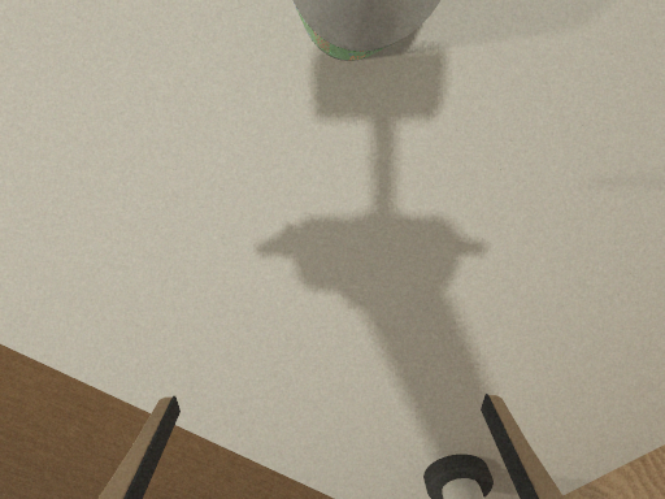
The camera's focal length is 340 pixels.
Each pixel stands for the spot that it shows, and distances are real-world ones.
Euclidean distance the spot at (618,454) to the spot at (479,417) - 22 cm
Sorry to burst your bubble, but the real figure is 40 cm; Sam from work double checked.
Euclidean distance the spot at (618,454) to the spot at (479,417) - 40 cm
